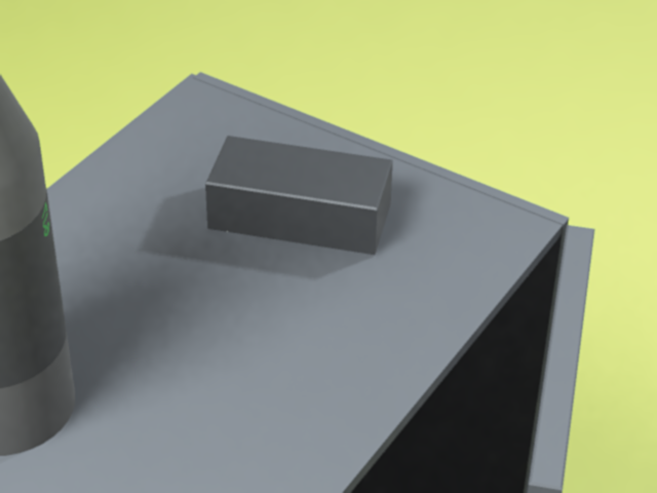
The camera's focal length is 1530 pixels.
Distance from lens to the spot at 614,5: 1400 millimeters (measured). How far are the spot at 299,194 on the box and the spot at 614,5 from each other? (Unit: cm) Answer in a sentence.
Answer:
A straight line from the spot at 299,194 on the box to the spot at 614,5 would be 93.5 cm long.
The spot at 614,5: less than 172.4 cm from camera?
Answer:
yes
